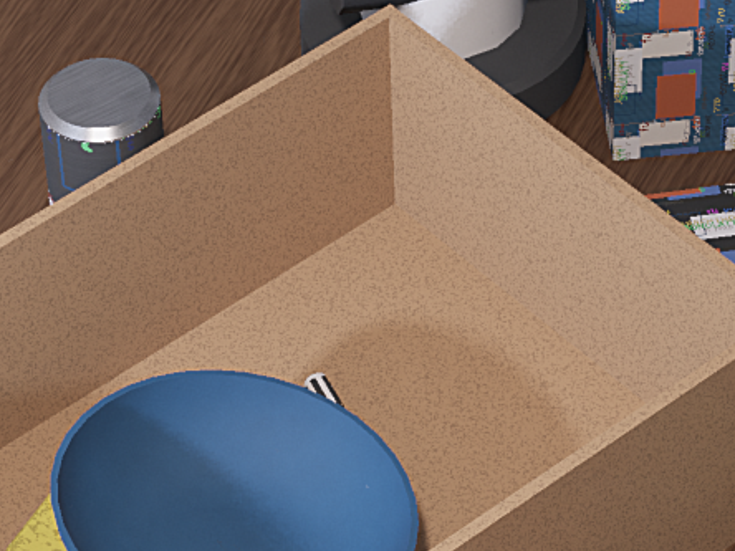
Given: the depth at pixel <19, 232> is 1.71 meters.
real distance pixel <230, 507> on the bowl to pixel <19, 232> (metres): 0.15
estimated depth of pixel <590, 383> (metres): 1.8
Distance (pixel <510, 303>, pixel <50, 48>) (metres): 0.29
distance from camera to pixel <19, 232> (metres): 1.71
